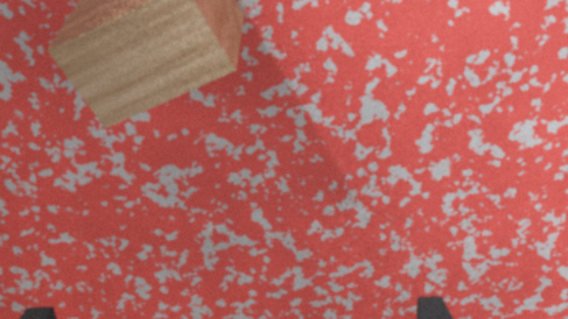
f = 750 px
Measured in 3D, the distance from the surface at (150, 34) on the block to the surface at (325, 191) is 14.4 centimetres.
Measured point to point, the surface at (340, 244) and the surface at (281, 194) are 4.7 centimetres apart.
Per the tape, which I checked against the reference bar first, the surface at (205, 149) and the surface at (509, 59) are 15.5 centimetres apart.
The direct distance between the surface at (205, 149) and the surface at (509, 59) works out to 15.5 centimetres.
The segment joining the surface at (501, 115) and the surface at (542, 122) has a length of 2.2 centimetres.
